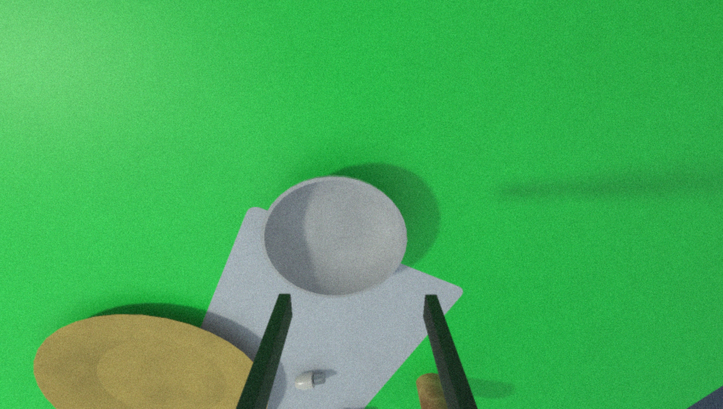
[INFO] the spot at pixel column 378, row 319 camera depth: 35 centimeters.
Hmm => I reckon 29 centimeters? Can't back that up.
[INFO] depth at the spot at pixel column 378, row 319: 35 centimeters.
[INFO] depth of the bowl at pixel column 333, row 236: 29 centimeters.
